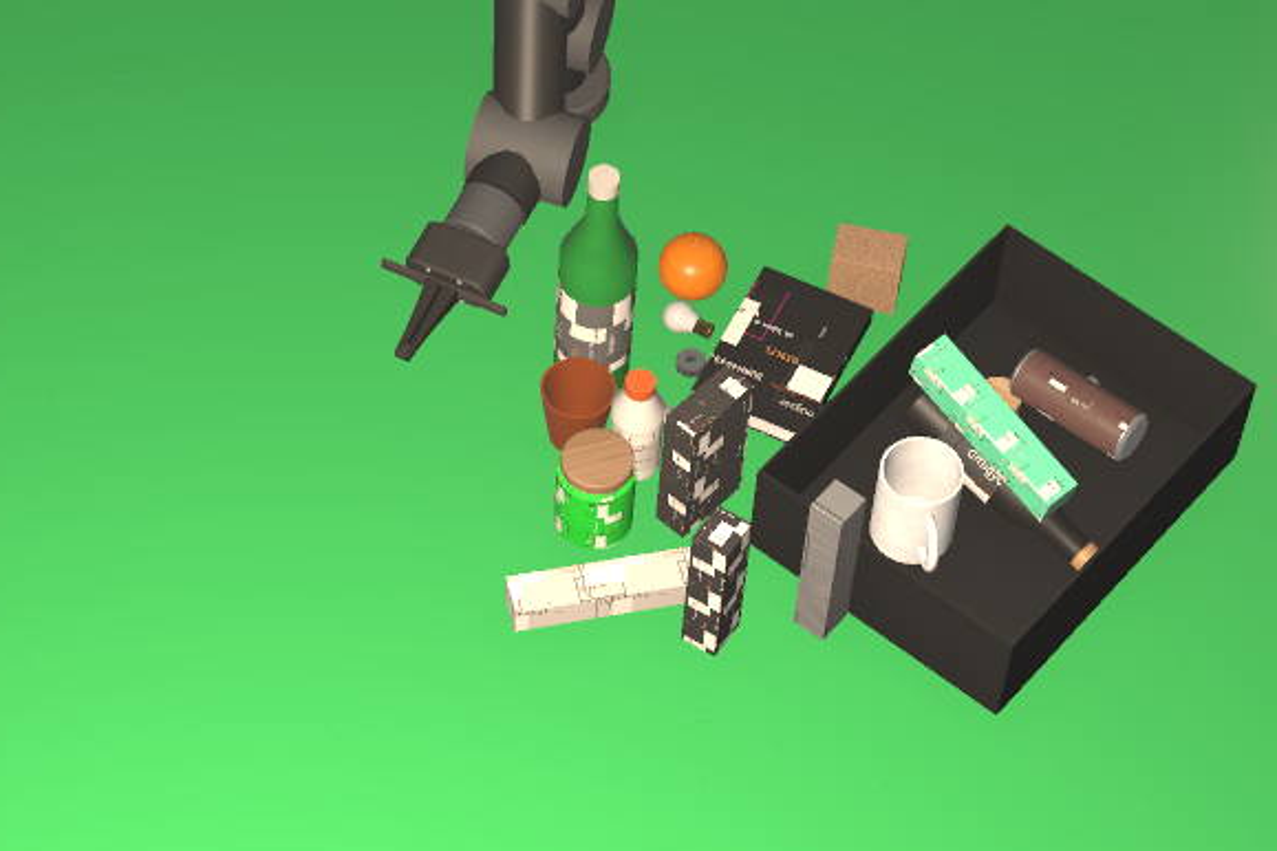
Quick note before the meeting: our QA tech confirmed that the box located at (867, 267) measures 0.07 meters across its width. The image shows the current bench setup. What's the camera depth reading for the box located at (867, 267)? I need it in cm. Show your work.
Physical span ≈ 7.0 cm, as given
Endpoints: (833, 261), (900, 275)
Span in the image = √((900 - 833)² + (275 - 261)²) = 68 px
Focal length ≈ 4090 px
Depth = focal length · physical span / span in the image = 4090 · 7.0 / 68 = 421.0 cm
